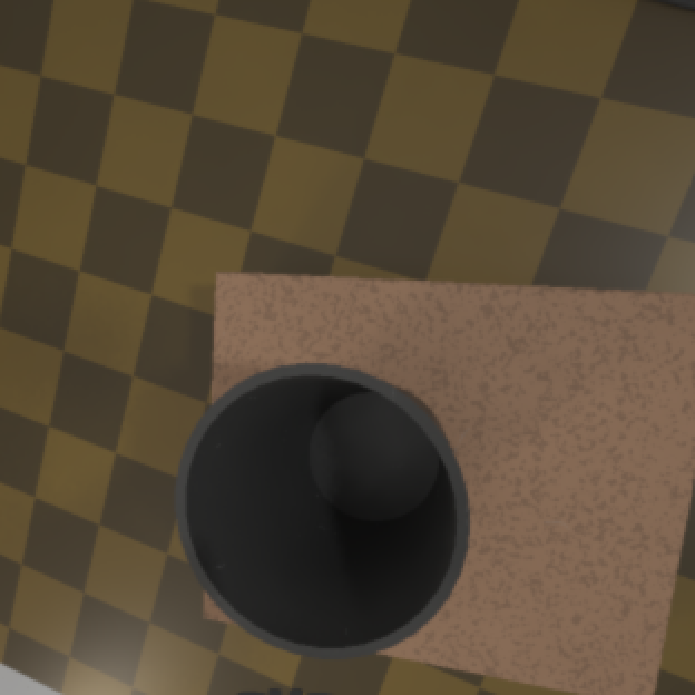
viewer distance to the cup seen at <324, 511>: 23.4 centimetres.
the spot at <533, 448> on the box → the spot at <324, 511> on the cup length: 7.5 centimetres.
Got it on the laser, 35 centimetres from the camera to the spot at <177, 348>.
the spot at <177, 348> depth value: 35 centimetres.
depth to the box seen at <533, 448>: 25.2 centimetres.
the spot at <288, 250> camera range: 33.5 centimetres.
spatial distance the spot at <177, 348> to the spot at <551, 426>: 19.4 centimetres.
